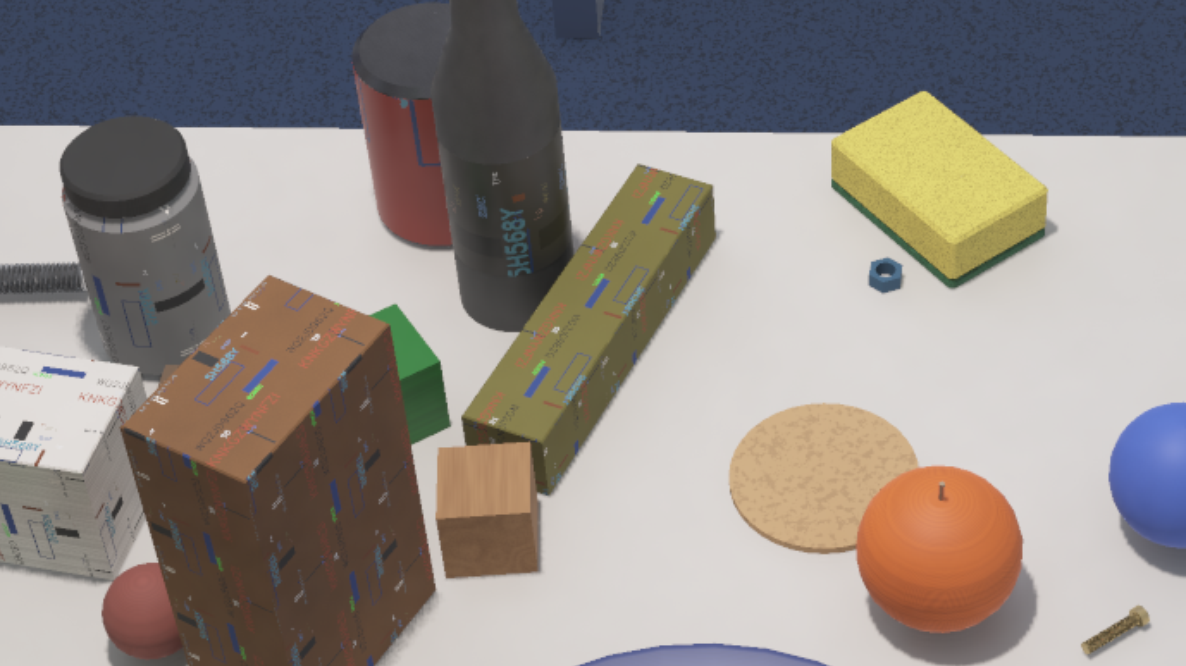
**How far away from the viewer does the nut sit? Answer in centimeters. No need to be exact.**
135

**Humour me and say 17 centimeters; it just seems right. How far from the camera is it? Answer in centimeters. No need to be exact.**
135

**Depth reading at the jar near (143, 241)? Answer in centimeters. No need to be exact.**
124

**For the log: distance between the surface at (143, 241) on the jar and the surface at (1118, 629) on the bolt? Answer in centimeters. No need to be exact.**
49

